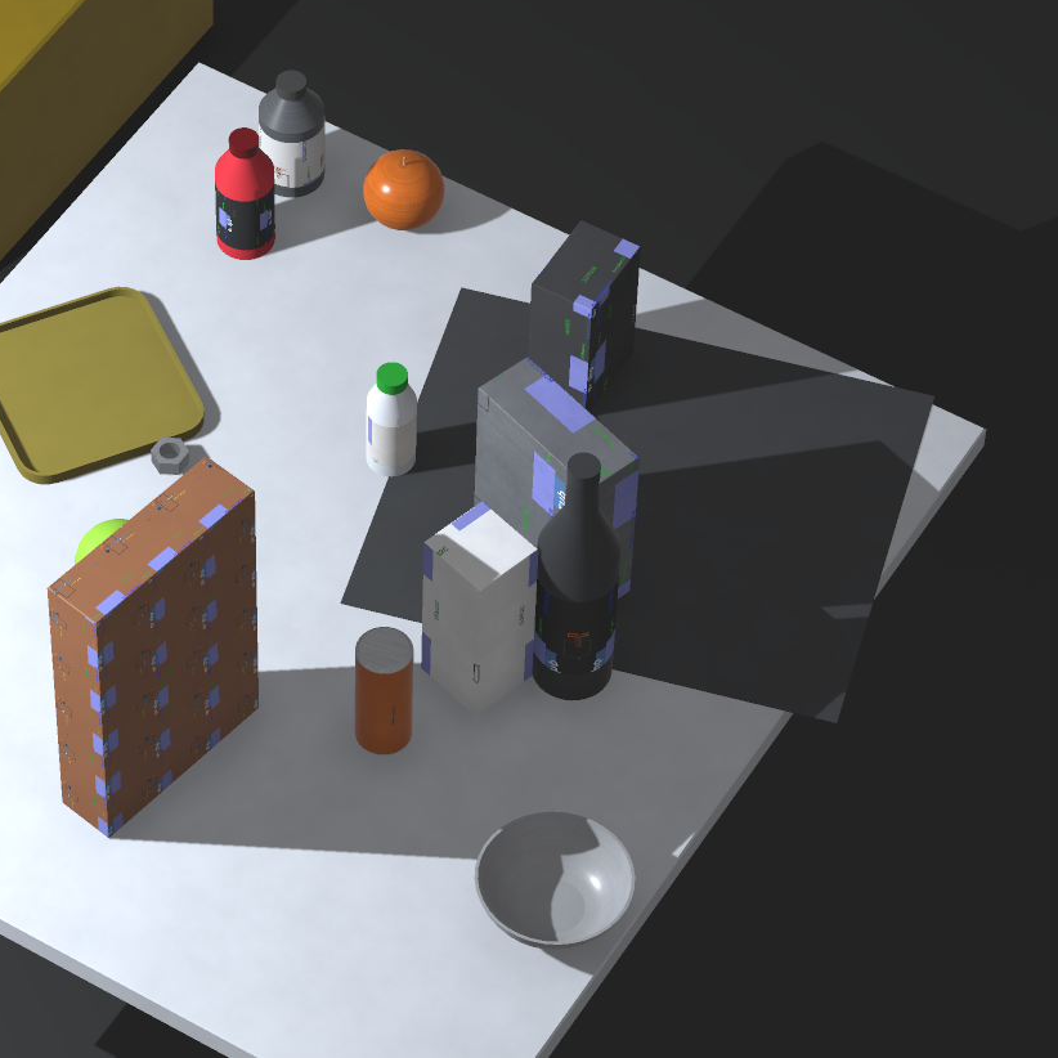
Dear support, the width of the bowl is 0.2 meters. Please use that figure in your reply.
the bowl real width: 0.2 meters
